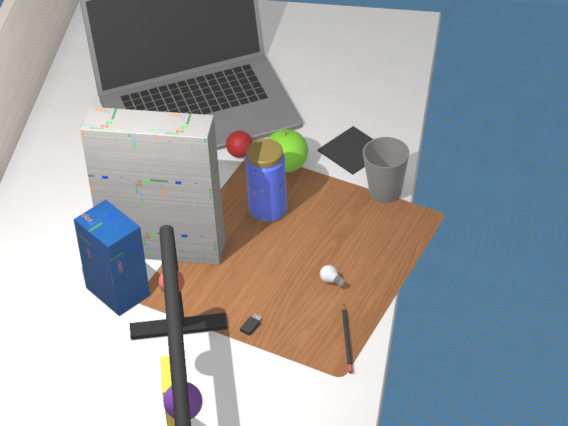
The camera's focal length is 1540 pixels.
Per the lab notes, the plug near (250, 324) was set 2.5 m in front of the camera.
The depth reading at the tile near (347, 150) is 2.8 m.
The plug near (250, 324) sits 2.5 m from the camera.
